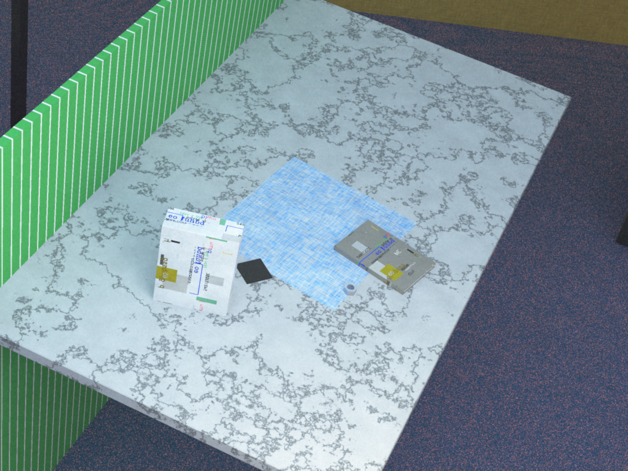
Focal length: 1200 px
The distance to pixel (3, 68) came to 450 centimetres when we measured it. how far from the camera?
450 centimetres from the camera.
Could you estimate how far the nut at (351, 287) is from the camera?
263 centimetres from the camera.
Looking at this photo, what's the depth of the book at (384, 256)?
The camera is 272 centimetres from the book at (384, 256).
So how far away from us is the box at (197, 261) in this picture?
It's 242 centimetres away.
